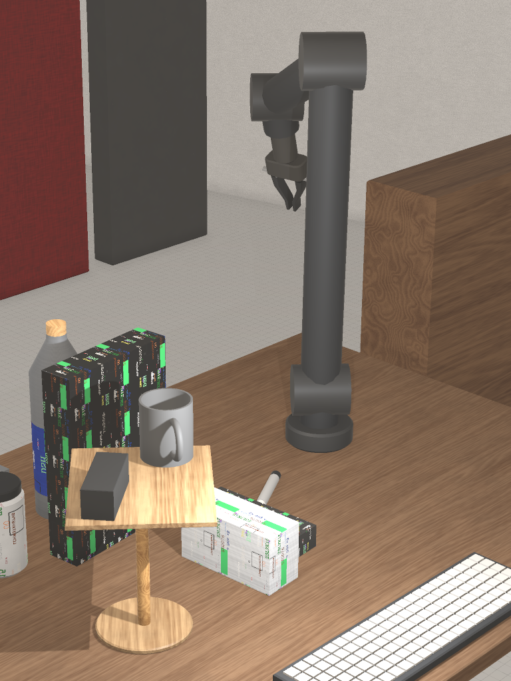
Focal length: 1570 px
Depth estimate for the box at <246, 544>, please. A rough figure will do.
Close to 2.2 metres.

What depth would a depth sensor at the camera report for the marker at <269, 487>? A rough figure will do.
2.5 metres or so.

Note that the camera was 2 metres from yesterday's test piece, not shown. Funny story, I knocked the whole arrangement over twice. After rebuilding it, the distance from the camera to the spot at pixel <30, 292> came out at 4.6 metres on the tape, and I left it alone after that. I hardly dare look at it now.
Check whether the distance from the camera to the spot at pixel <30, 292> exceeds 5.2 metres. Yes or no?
no

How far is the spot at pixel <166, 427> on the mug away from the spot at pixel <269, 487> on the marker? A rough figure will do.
0.4 metres

